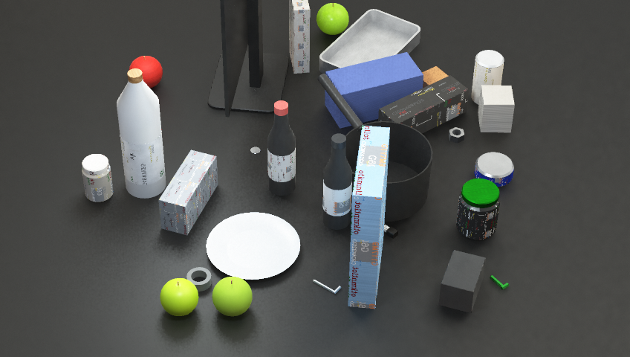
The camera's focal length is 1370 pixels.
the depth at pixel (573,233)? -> approx. 2.91 m
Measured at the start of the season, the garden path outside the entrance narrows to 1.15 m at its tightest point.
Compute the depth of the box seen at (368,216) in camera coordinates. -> approx. 2.58 m
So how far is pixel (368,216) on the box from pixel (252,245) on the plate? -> approx. 0.38 m
